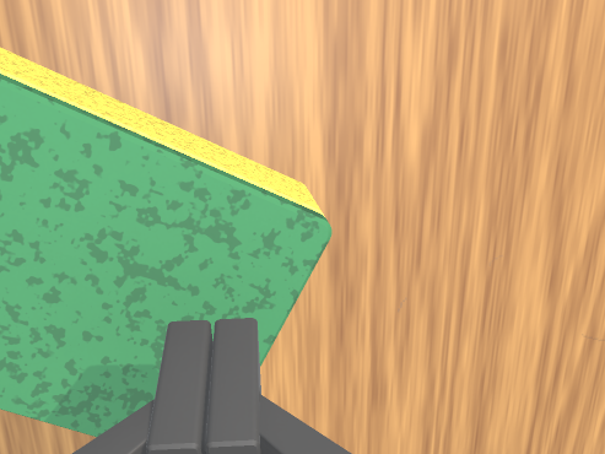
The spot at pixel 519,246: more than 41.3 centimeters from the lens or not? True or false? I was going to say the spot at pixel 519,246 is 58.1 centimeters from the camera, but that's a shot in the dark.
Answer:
False
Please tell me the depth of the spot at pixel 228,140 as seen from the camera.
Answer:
It's 14.3 centimeters away.
